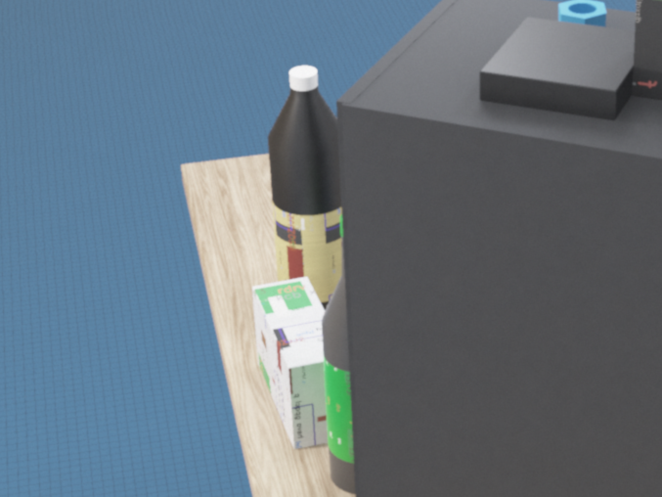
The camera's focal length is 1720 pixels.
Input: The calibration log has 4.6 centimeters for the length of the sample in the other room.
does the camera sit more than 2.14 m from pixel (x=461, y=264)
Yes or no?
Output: No.
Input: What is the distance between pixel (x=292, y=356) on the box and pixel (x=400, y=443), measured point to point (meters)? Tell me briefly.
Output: They're about 0.27 m apart.
